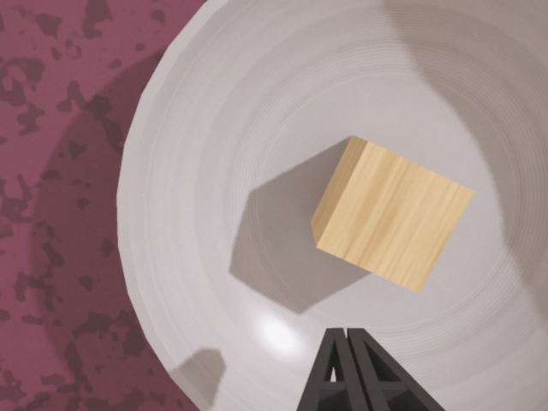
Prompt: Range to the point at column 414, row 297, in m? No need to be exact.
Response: 0.17

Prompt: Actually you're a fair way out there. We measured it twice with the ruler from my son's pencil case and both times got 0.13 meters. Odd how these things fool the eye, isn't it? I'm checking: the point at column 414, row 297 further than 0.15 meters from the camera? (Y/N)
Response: N

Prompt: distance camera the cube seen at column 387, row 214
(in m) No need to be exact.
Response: 0.1

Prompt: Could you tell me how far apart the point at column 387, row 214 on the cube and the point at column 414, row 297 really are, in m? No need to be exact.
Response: 0.04

